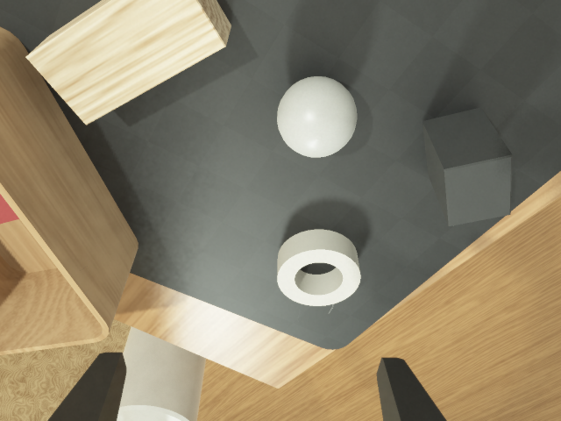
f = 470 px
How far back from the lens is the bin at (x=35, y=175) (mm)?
227 mm or so.
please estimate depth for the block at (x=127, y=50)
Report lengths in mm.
Estimated at 208 mm.
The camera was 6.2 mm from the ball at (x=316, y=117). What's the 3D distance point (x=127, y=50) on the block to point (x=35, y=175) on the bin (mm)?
~77 mm
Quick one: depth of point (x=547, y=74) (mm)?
I'd estimate 245 mm.
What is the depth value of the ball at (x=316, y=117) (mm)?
About 219 mm, going by the photo. Is 6.2 mm a typo?
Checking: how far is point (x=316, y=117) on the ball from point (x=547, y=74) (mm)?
Close to 124 mm.
